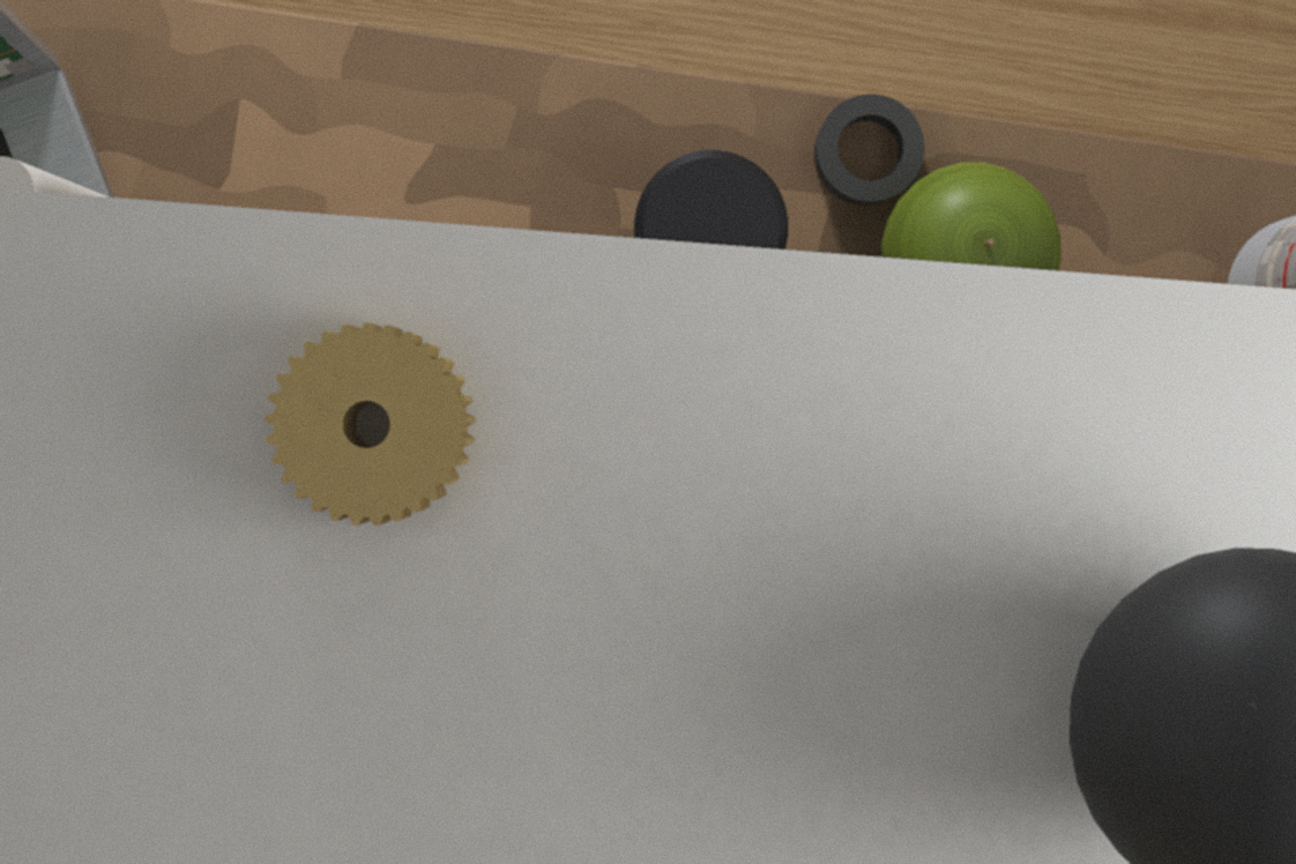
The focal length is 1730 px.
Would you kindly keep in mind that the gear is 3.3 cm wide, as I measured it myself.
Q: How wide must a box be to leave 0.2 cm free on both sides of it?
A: 3.7 cm
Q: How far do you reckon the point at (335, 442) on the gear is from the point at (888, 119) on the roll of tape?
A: 48 cm
